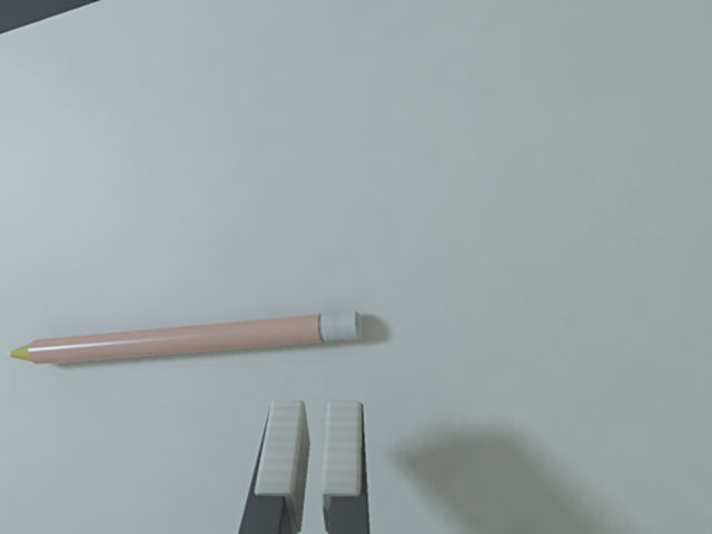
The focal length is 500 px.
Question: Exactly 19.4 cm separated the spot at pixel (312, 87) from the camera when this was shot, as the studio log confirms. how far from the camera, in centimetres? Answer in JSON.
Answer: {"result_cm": 19.4}

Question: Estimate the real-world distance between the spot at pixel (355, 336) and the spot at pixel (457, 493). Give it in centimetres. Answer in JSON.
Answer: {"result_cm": 6.7}

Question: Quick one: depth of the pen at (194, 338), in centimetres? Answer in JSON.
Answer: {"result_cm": 18.5}

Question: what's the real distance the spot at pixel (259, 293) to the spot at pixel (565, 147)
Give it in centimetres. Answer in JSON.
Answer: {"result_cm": 12.5}

